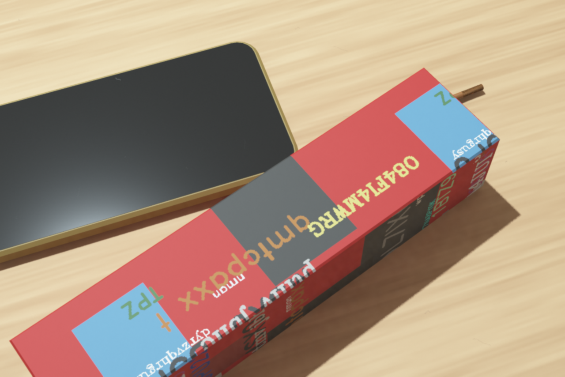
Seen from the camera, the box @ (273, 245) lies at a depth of 33.8 cm.
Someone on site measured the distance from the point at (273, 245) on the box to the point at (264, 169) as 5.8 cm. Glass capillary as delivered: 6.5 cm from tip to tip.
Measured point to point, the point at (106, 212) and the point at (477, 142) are 15.1 cm apart.
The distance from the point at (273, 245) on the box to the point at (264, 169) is 5.8 cm.
